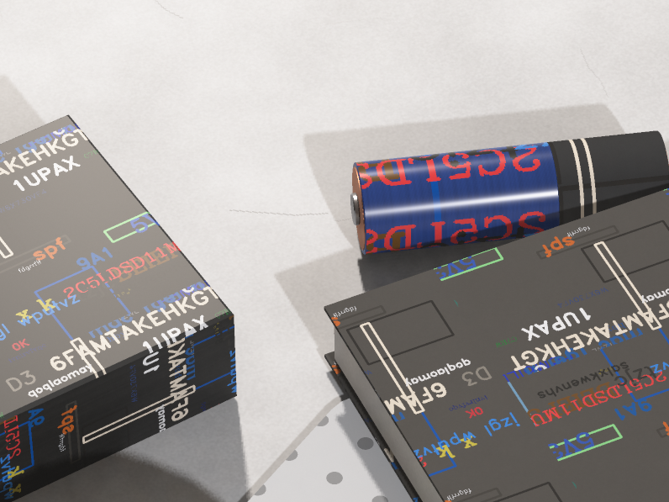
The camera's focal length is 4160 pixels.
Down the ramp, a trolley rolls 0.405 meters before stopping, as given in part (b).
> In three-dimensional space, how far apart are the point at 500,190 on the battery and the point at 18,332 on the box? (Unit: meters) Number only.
0.116
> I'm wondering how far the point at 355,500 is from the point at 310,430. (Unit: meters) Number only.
0.024
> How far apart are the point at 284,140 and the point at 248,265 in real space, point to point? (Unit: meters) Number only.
0.04
